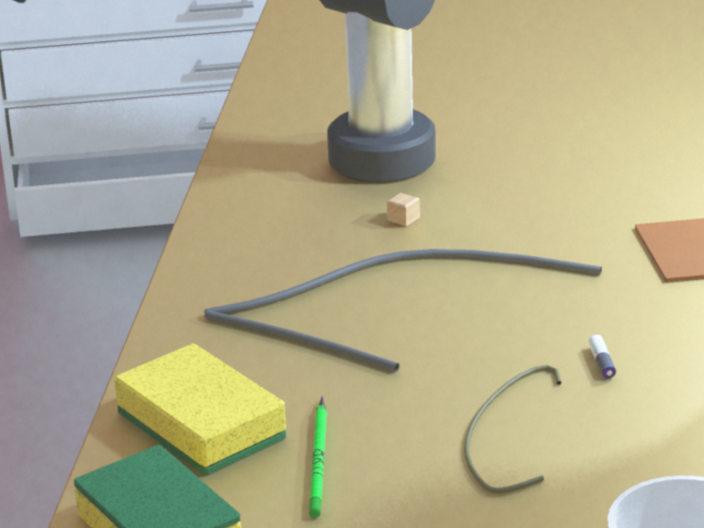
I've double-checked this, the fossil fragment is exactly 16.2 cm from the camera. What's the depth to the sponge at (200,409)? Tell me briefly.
Relative to the camera, the sponge at (200,409) sits at a depth of 126.4 cm.

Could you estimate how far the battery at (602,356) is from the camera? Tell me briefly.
In camera coordinates, the battery at (602,356) has a depth of 134.4 cm.

